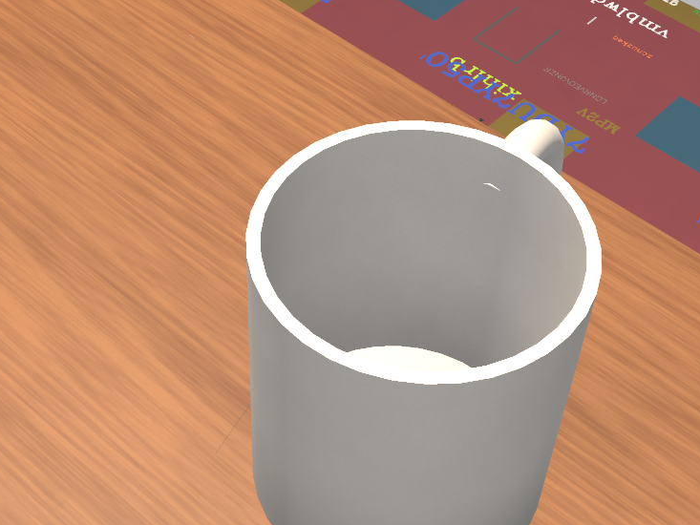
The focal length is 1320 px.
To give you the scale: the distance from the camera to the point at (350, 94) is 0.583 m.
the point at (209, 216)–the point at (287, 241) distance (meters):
0.127
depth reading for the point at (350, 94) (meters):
0.583
